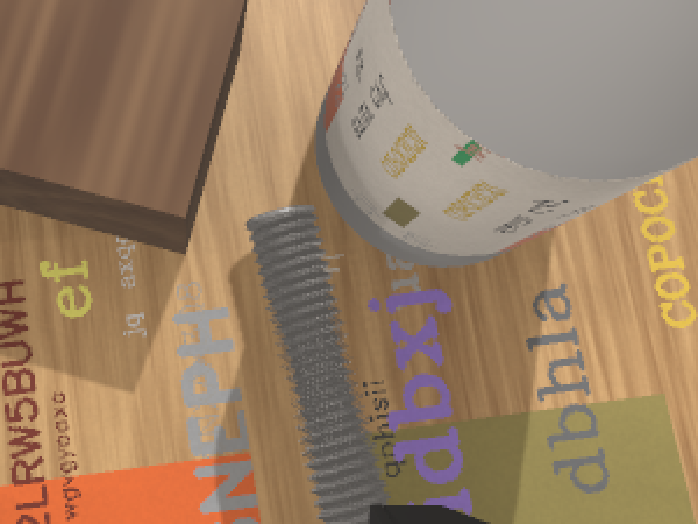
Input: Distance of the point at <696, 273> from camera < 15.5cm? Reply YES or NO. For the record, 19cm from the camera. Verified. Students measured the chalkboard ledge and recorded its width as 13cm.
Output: NO
